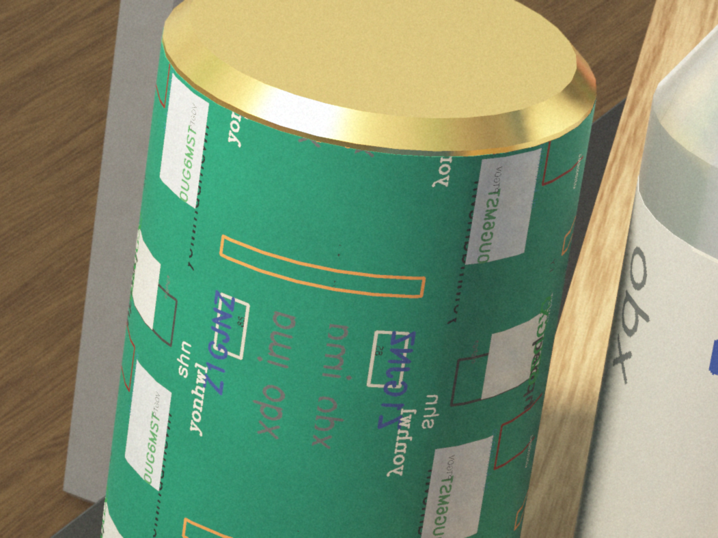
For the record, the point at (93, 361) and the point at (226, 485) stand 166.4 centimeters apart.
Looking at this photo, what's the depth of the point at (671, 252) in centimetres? The z-distance from the camera to the point at (671, 252) is 68.7 centimeters.
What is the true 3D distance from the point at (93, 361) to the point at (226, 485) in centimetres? A straight line from the point at (93, 361) to the point at (226, 485) would be 166.4 centimeters long.
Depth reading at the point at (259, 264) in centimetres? The point at (259, 264) sits 68 centimeters from the camera.
